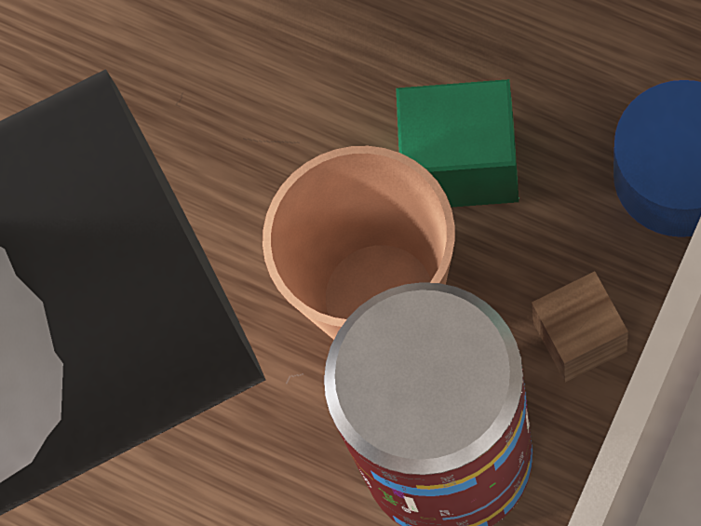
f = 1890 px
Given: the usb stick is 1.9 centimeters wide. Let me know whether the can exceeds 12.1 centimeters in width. no
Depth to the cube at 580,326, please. 72.1 centimeters
